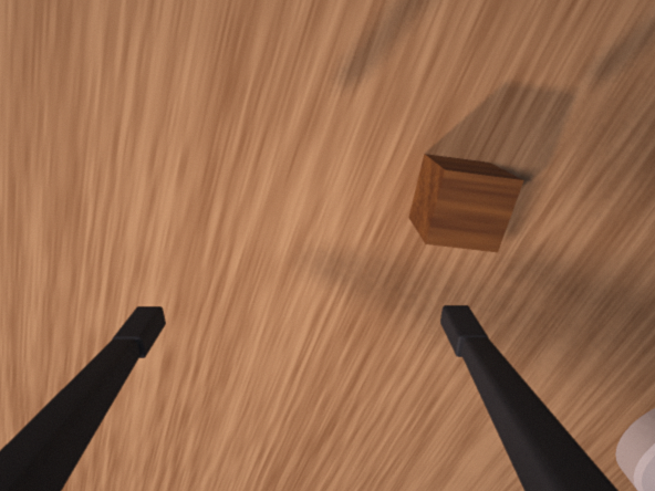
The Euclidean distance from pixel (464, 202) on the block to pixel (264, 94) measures 0.1 meters.
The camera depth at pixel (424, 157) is 0.184 meters.
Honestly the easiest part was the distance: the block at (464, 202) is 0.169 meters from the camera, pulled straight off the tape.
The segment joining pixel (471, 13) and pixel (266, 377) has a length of 0.233 meters.
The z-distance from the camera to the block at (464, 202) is 0.169 meters.
